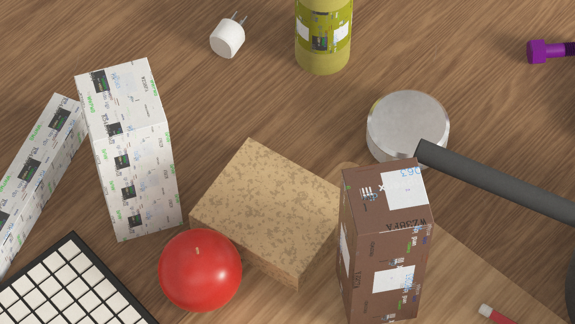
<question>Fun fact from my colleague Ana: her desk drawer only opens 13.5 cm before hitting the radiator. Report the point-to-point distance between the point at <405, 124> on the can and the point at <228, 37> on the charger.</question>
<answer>21.4 cm.</answer>
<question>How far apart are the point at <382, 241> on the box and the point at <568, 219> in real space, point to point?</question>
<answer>20 cm.</answer>
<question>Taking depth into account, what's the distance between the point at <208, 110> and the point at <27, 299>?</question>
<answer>28.2 cm.</answer>
